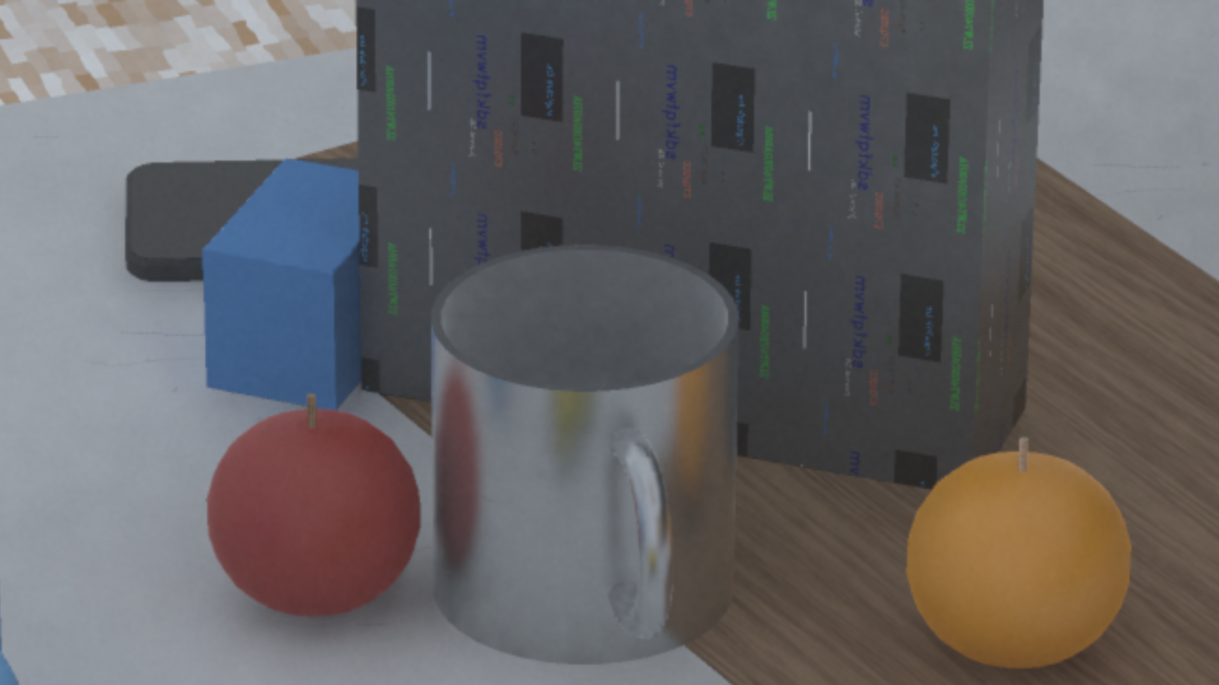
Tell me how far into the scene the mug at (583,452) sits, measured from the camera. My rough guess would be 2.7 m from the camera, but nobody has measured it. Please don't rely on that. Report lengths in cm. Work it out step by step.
Actual size ≈ 12.7 cm
Endpoints: (585, 245), (585, 663)
Apparent size = 663 - 245 = 418 px
Focal length ≈ 6920 px
Distance = focal length × actual size / apparent size = 6920 × 12.7 / 418 = 210.2 cm
